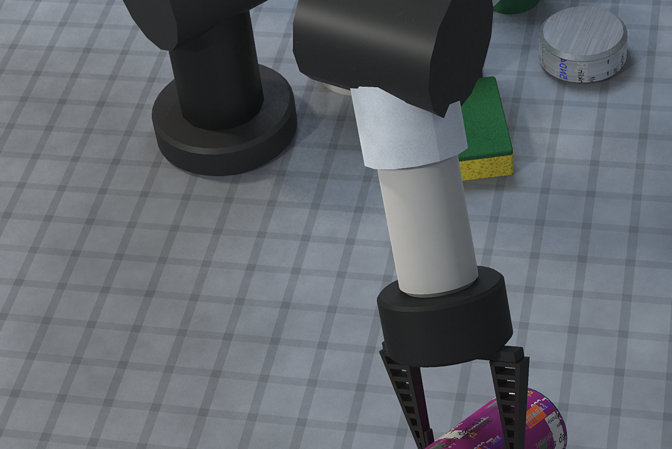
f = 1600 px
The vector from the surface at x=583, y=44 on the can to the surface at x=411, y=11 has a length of 74.2cm.
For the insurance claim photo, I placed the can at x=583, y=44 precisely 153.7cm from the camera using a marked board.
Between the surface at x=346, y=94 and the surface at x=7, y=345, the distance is 42.1cm.
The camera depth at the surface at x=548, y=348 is 131.6cm.
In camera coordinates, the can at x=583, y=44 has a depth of 153.7cm.
